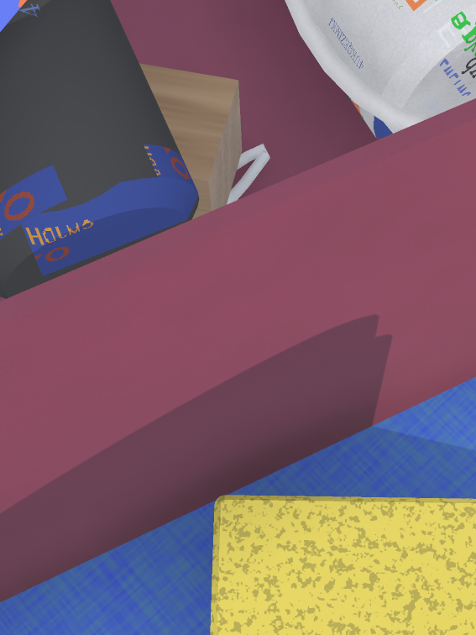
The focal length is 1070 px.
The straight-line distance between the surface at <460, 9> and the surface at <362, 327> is 0.12 m.
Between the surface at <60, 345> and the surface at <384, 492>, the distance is 0.17 m.
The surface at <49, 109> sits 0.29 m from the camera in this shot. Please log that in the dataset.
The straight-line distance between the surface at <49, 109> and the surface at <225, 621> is 0.15 m.
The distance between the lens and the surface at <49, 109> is 0.29 m.
